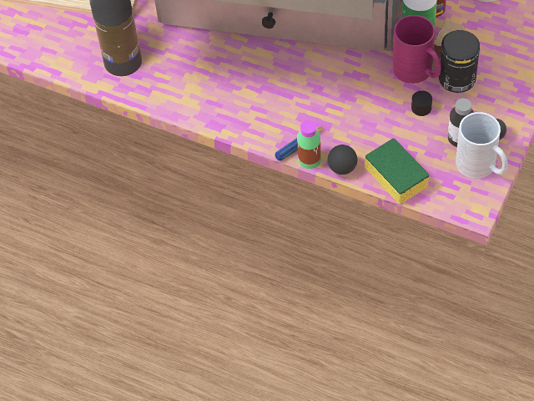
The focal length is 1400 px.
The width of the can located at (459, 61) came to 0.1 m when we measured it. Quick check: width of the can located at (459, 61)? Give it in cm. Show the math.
Physical size ≈ 10.0 cm (from the question)
No estimate is needed, so the answer is 10.0 cm.
